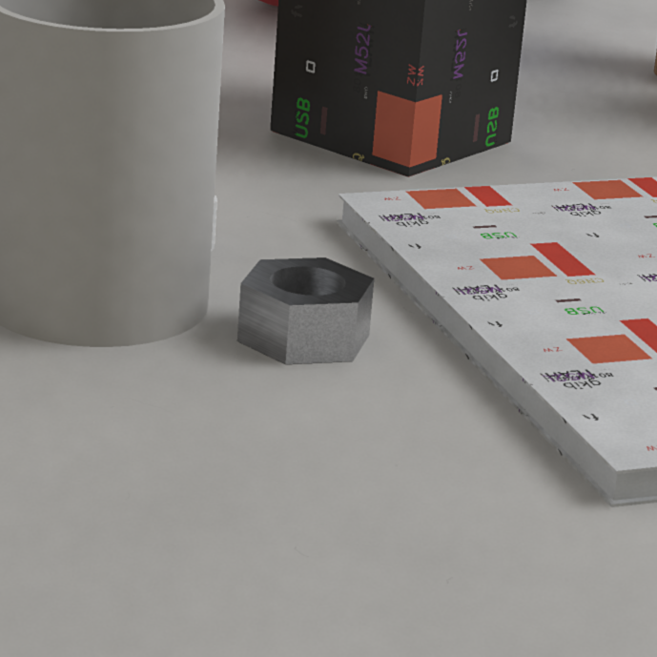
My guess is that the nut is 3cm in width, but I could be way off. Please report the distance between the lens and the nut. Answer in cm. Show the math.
Real size ≈ 4.2 cm
Edges: (240, 307), (370, 315)
Size in pixels = √((370 - 240)² + (315 - 307)²) = 130 px
Focal length ≈ 2100 px
Distance from the camera = focal length × real size / size in pixels = 2100 × 4.2 / 130 = 67.8 cm
